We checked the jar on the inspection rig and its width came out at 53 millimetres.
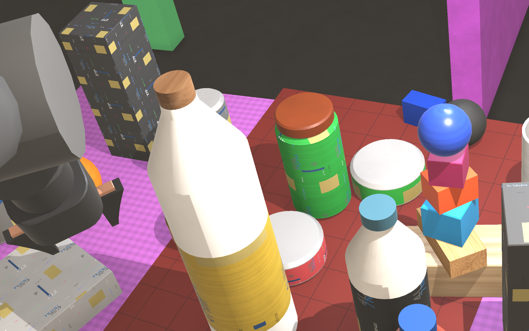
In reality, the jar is 53 millimetres wide.
